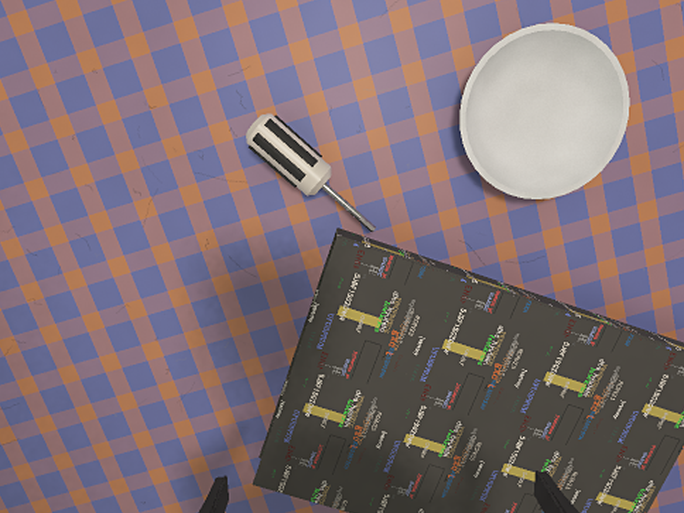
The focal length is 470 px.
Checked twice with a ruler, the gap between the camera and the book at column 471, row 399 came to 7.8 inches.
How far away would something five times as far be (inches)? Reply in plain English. Going by the figure you gave, it's 39 inches.
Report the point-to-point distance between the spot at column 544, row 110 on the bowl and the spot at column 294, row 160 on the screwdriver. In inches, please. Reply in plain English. 4 inches
